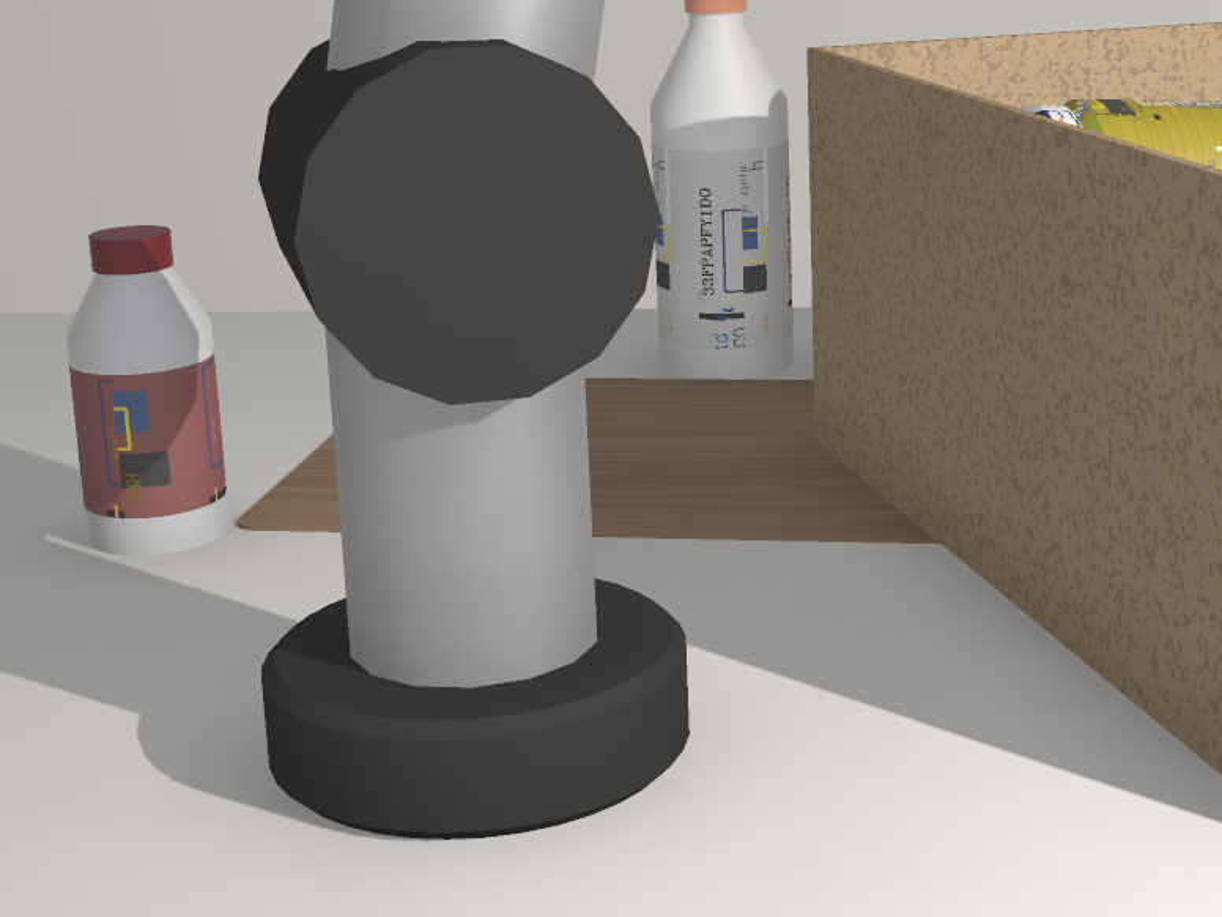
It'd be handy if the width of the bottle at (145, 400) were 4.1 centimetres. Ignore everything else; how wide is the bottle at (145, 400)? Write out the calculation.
Depth ≈ 81.7 cm
Edges: (73, 397), (216, 383)
Span in pixels = √((216 - 73)² + (397 - 383)²) = 144 px
Focal length ≈ 2160 px
Actual span = depth × span in pixels / focal length = 81.7 × 144 / 2160 = 5.4 cm
